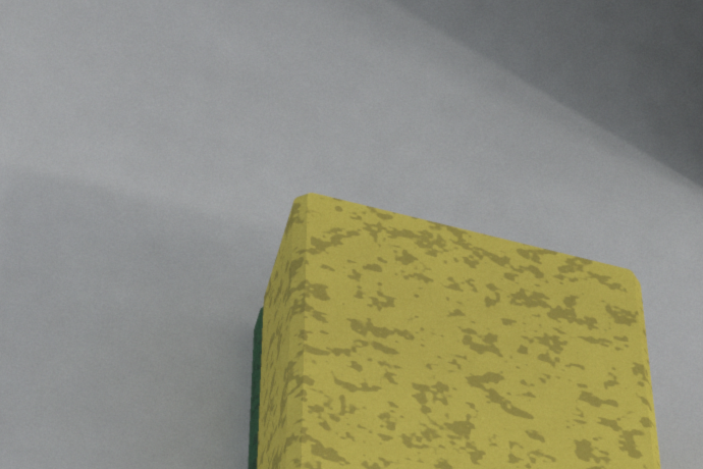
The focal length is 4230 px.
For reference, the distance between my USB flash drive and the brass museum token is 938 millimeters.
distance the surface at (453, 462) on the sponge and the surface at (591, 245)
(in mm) about 146 millimeters
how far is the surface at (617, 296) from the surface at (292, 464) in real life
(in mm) about 95 millimeters
